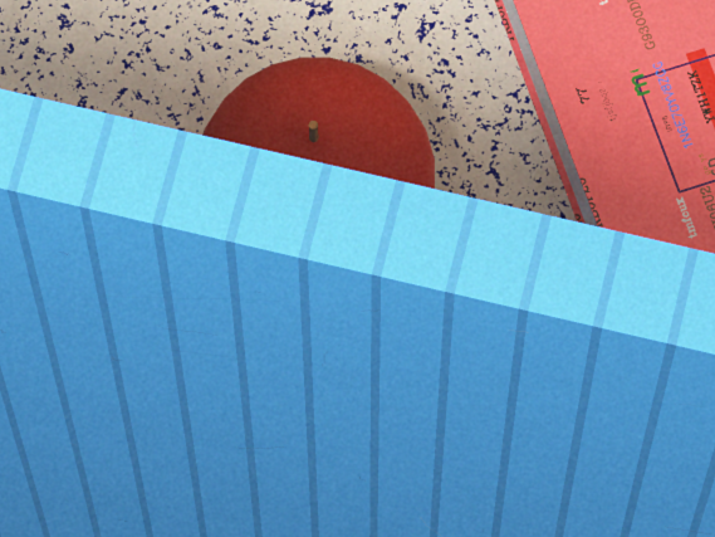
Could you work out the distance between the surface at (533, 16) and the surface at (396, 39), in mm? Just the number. 50
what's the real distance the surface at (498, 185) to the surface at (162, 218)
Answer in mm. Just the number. 383
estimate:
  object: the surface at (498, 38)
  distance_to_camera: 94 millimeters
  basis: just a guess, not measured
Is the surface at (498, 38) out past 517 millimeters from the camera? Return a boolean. True
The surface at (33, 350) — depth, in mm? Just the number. 859
